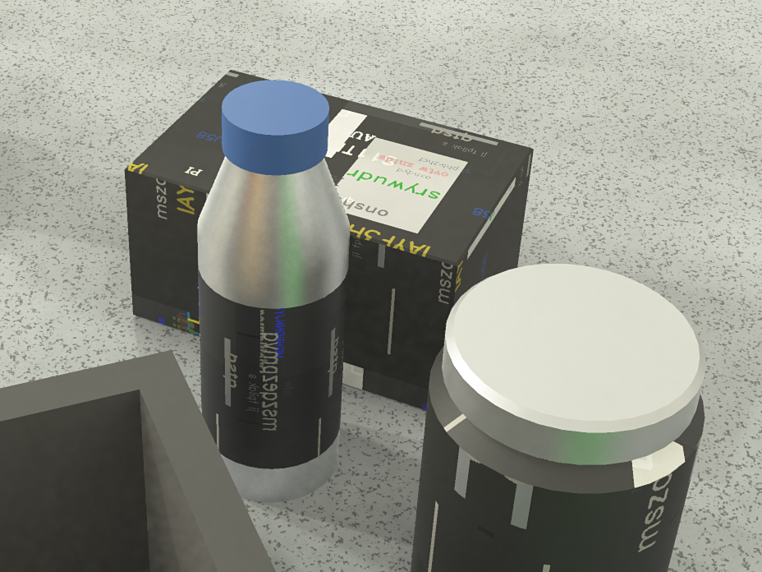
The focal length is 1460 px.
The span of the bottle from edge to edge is 0.044m.
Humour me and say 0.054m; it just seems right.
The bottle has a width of 0.044m.
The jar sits 0.357m from the camera.
